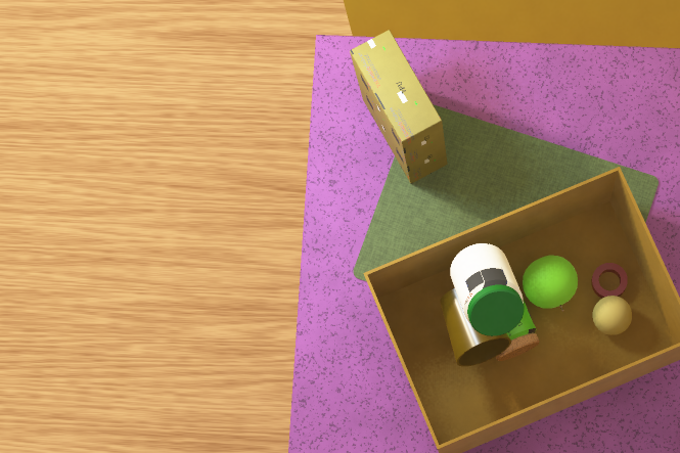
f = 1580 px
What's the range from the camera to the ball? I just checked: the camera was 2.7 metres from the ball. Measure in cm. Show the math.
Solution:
Distance from the camera = 270.0 cm (from the question)
So the depth is 270.0 cm.
